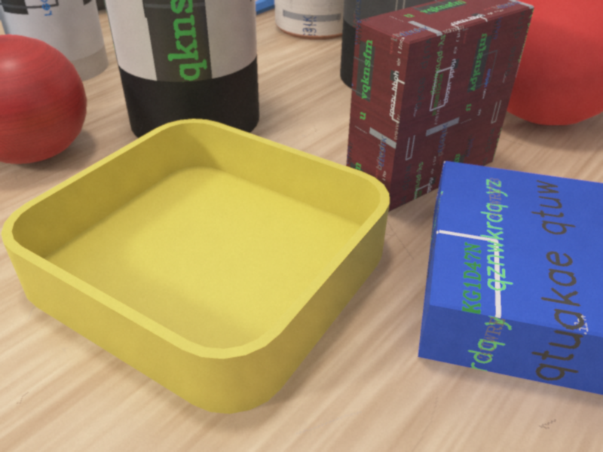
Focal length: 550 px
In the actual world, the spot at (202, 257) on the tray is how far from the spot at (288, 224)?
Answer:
0.042 m
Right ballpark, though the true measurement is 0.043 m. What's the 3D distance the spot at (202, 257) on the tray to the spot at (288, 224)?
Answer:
0.043 m
